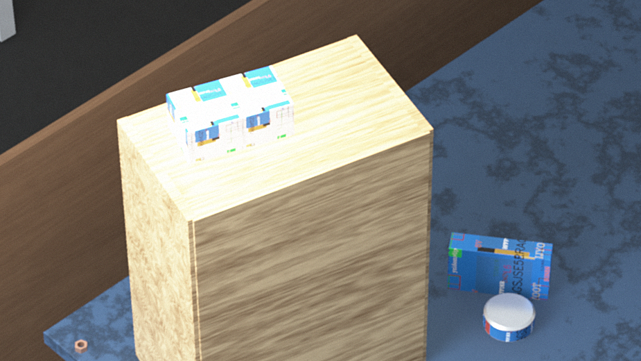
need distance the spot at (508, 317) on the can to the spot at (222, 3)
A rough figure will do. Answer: 1.8 meters
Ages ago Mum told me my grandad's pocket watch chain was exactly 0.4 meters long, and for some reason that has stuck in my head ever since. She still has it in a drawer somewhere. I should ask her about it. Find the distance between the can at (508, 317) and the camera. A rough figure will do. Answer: 4.4 meters
